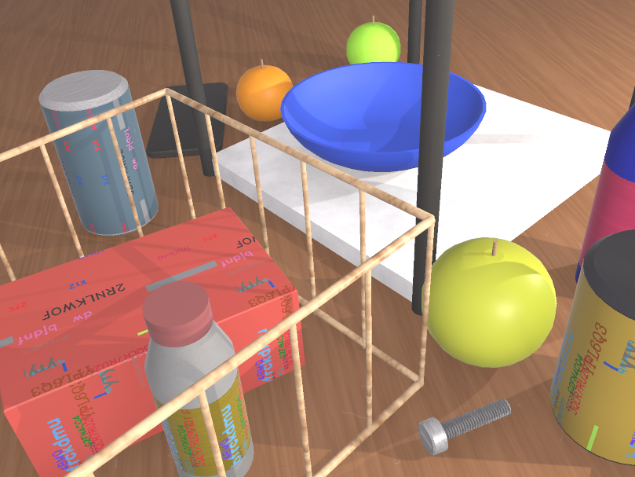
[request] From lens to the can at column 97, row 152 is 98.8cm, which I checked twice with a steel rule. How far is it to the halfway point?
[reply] That comes to 49.4cm.
